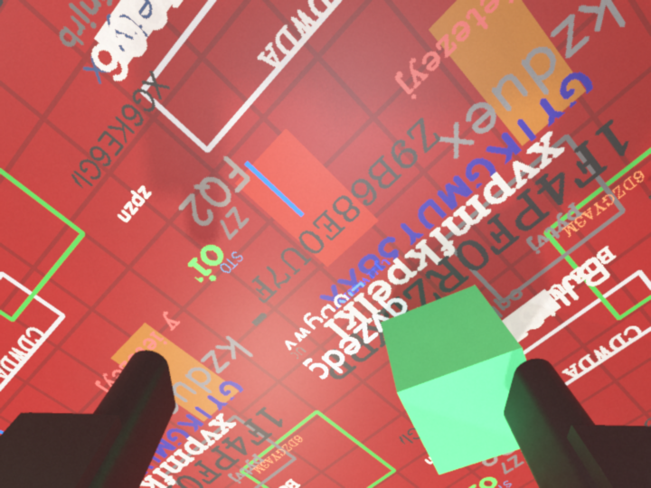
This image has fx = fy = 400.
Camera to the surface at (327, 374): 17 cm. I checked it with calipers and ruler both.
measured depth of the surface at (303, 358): 16.7 cm
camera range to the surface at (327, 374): 17 cm
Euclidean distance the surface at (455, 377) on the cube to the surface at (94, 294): 13.6 cm
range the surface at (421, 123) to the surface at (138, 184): 9.9 cm
